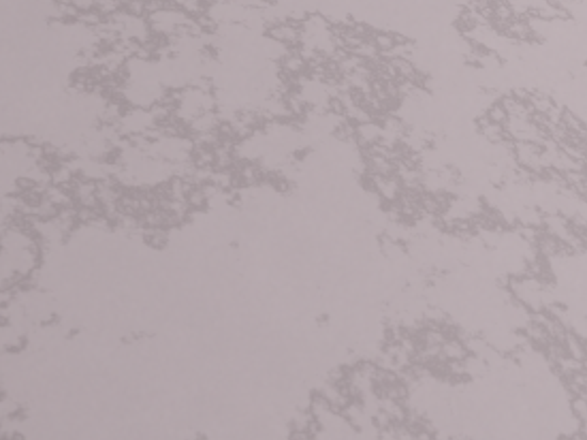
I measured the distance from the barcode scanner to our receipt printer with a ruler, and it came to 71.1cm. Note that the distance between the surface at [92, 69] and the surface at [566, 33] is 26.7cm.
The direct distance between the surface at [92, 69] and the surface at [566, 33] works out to 26.7cm.
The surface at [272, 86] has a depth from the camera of 35.1cm.
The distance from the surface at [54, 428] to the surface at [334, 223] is 14.1cm.
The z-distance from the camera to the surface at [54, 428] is 21.9cm.
